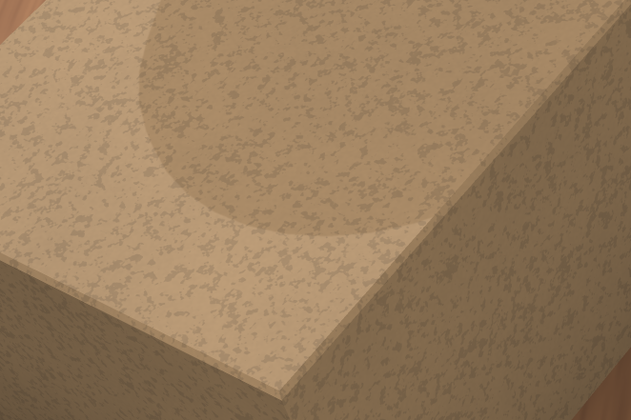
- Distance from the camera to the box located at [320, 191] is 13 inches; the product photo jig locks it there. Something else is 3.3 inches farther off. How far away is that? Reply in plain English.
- It works out to 16.3 inches.
